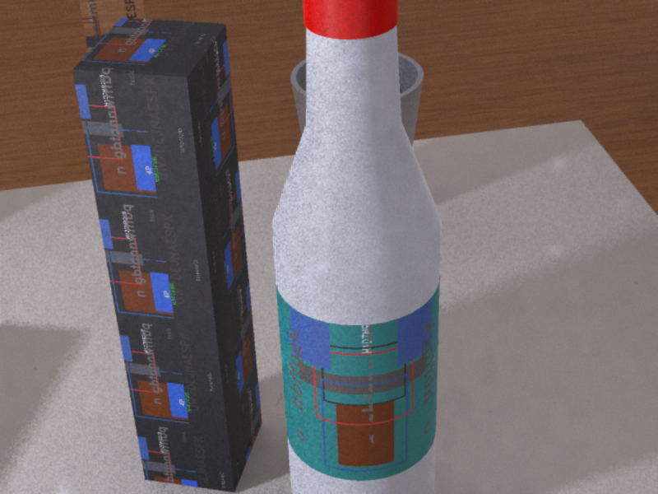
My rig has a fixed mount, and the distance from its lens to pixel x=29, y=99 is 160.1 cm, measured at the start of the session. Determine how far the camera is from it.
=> 160.1 cm
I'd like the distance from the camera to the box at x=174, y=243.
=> 29.6 cm
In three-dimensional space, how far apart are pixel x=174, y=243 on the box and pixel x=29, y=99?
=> 137.7 cm
